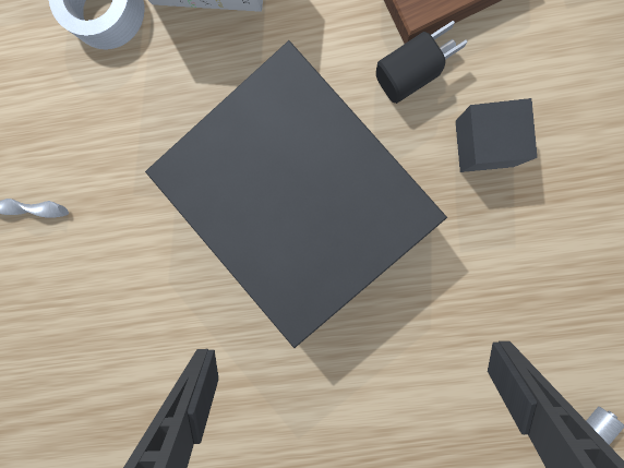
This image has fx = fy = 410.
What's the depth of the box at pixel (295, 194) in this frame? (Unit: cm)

21

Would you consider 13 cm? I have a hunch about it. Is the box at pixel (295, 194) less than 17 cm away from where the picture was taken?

No

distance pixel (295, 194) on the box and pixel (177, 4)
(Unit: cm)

15

